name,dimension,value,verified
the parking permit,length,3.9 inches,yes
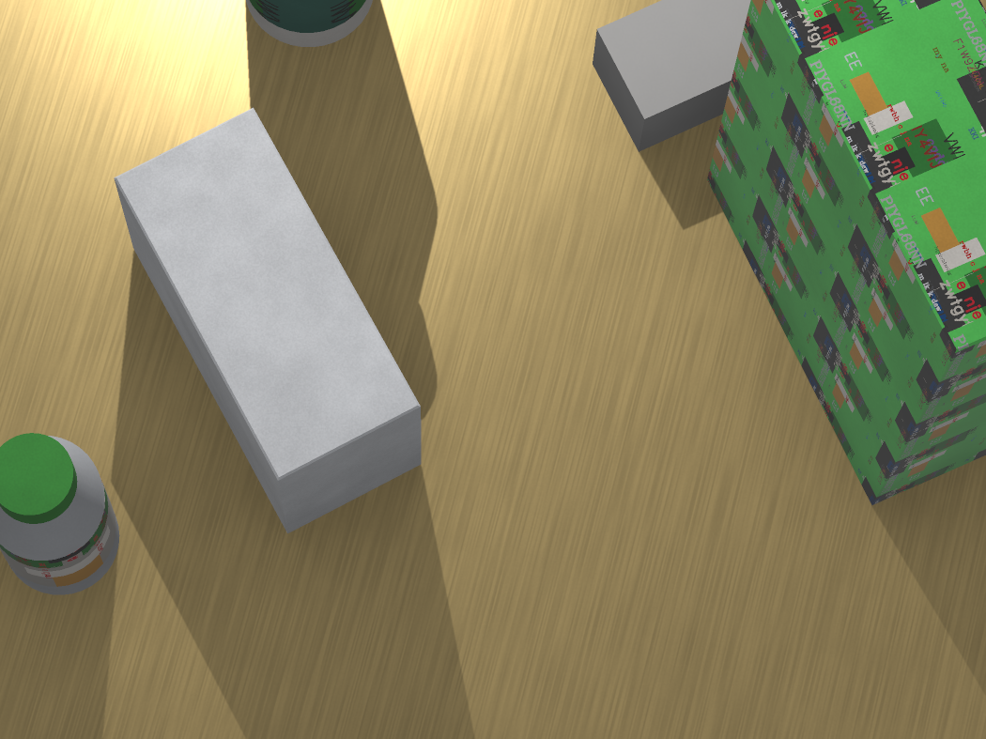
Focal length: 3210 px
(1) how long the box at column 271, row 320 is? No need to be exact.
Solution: 6 inches
